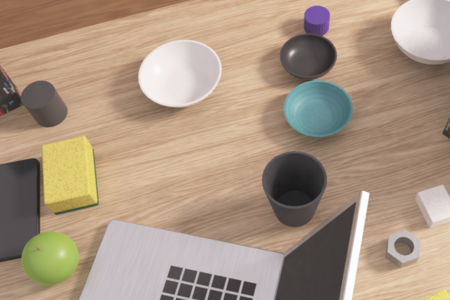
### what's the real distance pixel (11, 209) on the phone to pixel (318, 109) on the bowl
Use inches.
The distance is about 17.6 in.

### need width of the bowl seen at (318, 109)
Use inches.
About 3.8 in.

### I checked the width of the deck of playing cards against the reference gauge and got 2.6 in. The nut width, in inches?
It measures about 1.6 in.

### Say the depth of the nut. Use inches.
It's 26.4 in away.

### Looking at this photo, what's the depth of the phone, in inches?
That's 28.6 in.

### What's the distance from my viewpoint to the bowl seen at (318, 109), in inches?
The bowl seen at (318, 109) sits about 30.6 in away.

